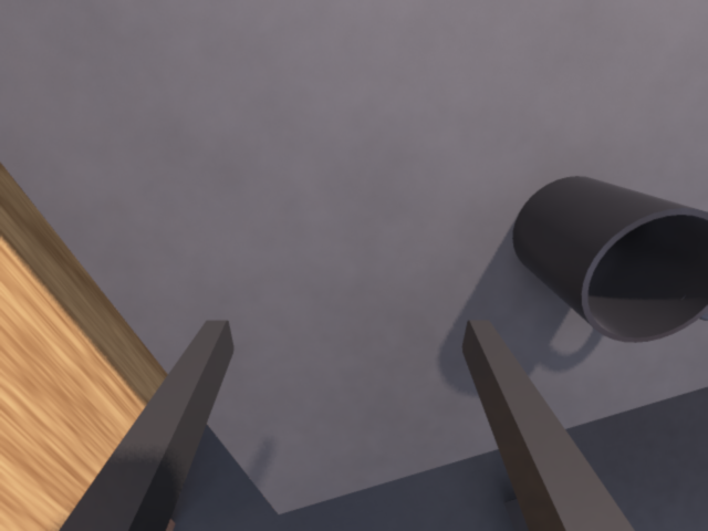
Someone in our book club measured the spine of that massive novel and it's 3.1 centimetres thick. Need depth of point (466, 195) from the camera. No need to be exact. Around 24 centimetres.
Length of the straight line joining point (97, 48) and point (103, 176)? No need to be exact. Around 7 centimetres.
